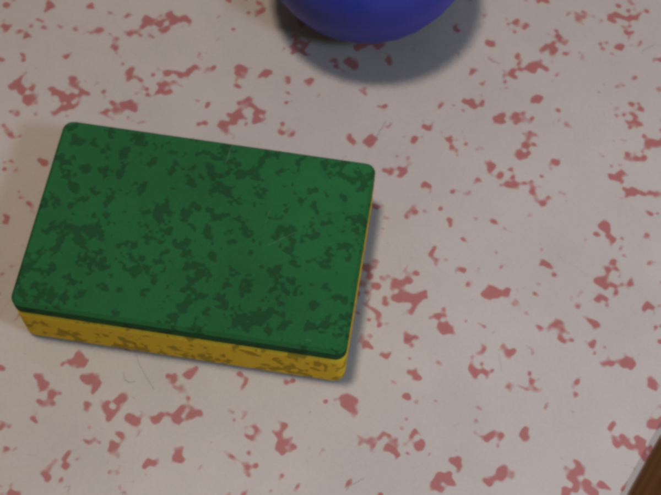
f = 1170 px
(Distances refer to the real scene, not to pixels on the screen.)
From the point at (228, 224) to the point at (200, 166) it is 2 cm.
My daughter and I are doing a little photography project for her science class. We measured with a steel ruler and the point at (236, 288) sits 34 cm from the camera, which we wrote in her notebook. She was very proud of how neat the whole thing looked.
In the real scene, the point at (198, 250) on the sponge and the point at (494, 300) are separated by 9 cm, point to point.
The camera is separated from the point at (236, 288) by 34 cm.
